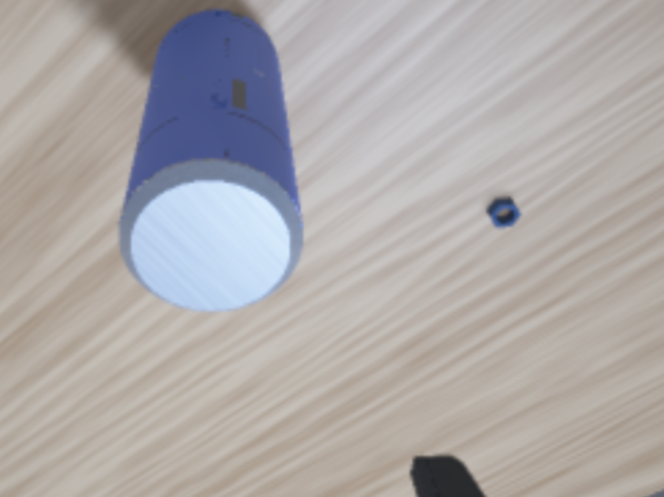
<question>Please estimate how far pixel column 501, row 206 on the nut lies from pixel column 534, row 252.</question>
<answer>That's roughly 1.6in.</answer>
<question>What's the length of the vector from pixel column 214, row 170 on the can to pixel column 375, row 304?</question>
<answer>Somewhere around 8.7in.</answer>
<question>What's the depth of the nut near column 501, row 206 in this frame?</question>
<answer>The nut near column 501, row 206 sits about 14.3in away.</answer>
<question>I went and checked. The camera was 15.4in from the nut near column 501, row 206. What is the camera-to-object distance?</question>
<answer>It's 15.4in away.</answer>
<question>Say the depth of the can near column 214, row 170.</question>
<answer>The depth is 8.1in.</answer>
